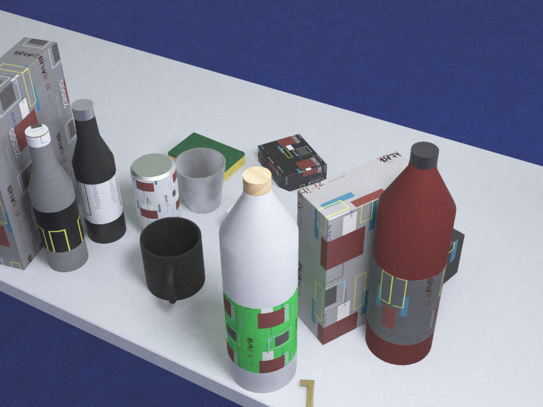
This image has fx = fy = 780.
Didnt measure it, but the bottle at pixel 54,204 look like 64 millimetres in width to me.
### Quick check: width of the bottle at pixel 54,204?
around 58 millimetres

